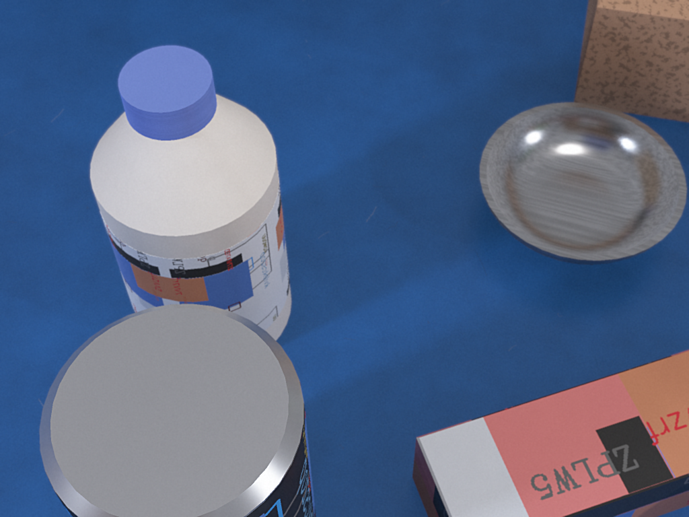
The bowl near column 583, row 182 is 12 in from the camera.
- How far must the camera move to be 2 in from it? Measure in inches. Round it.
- That would be 10 in.
